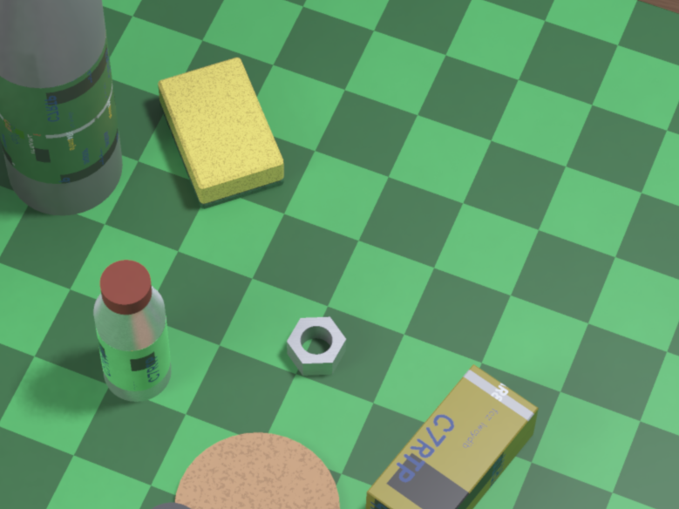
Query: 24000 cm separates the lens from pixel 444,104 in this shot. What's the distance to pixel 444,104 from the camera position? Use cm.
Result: That 24000 cm doesn't fit this picture. I'd estimate 158 cm.
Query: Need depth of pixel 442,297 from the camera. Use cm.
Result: 150 cm
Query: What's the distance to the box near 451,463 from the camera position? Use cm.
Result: 140 cm
